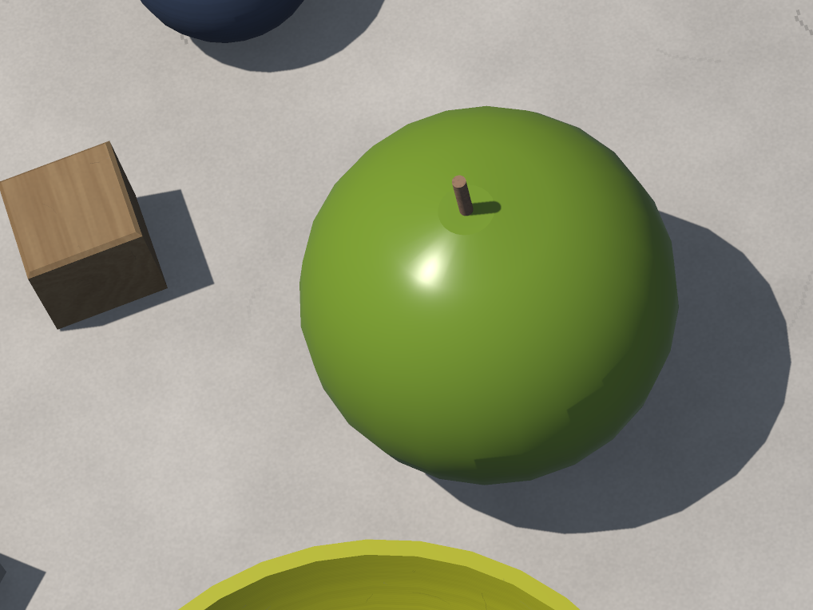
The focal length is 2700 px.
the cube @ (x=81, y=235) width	2.5 cm
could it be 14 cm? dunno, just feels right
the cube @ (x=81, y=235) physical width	2.5 cm
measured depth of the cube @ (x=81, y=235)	53.7 cm
